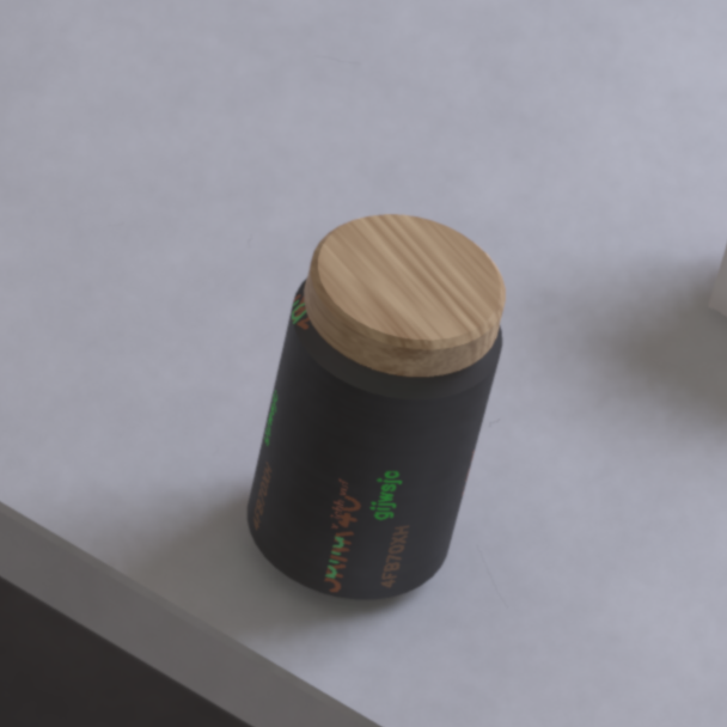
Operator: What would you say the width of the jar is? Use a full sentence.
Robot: For the jar, the width is 0.2 feet.
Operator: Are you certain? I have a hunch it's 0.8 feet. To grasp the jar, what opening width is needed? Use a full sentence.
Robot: For the jar, the width is 0.2 feet.
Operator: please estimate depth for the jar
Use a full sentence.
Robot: The jar has a depth from the camera of 4.8 feet.
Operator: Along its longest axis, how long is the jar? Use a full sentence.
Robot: The span of the jar along its longest direction is 0.4 feet.
